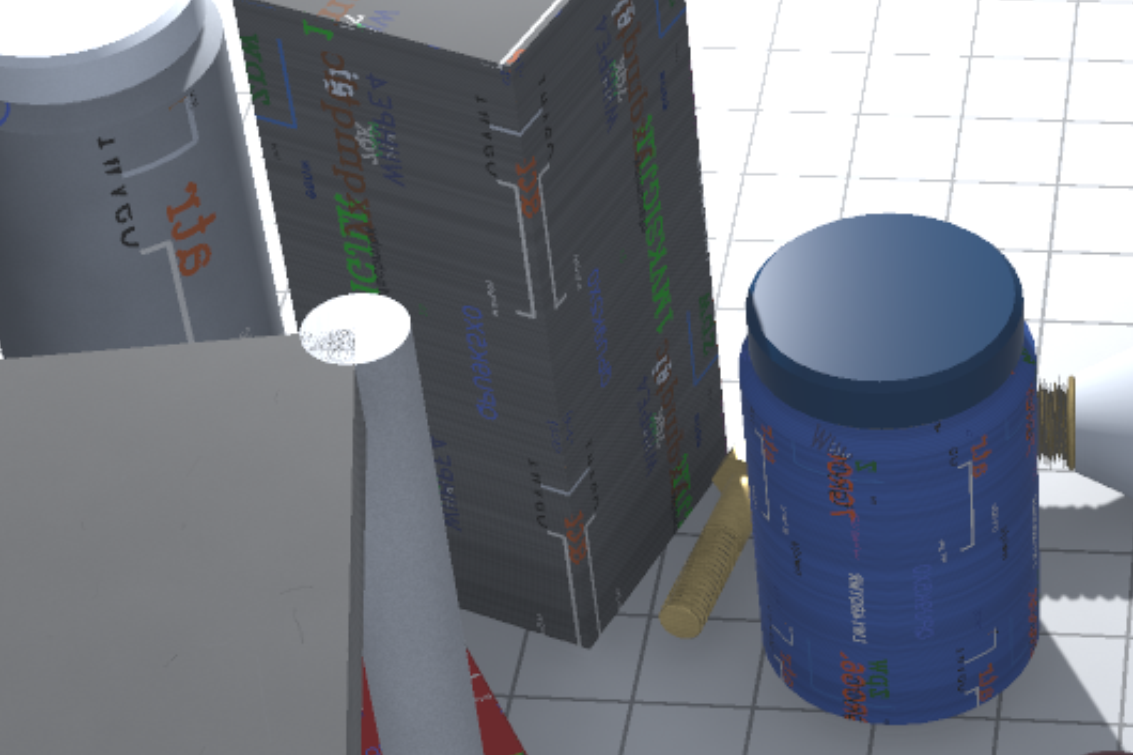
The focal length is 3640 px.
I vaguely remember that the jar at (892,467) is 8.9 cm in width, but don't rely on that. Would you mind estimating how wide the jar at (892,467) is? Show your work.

Depth ≈ 87.2 cm
Endpoints: (749, 472), (1038, 465)
Span in pixels = √((1038 − 749)² + (472 − 465)²) = 289 px
True span = depth × span in pixels ÷ focal length = 87.2 × 289 ÷ 3640 = 6.9 cm
